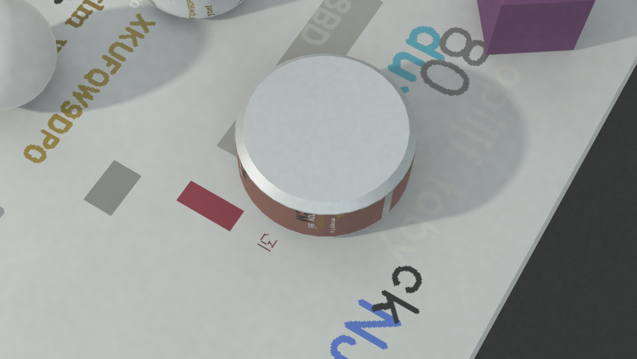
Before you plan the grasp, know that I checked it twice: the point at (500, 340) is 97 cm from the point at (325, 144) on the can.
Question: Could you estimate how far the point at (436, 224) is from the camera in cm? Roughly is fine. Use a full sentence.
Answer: Along the camera's viewing axis, the point at (436, 224) is 61 cm out.

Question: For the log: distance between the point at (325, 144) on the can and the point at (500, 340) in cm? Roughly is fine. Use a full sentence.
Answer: The Euclidean distance from the point at (325, 144) on the can to the point at (500, 340) measures 97 cm.

